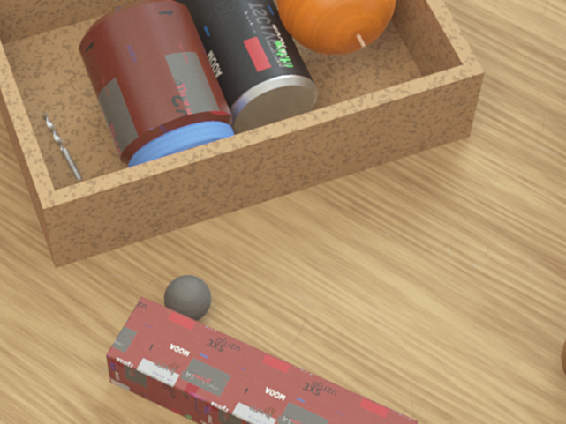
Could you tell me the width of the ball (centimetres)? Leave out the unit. 2.8
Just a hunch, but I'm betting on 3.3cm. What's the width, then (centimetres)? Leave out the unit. 2.8
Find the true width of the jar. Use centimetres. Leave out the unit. 7.6
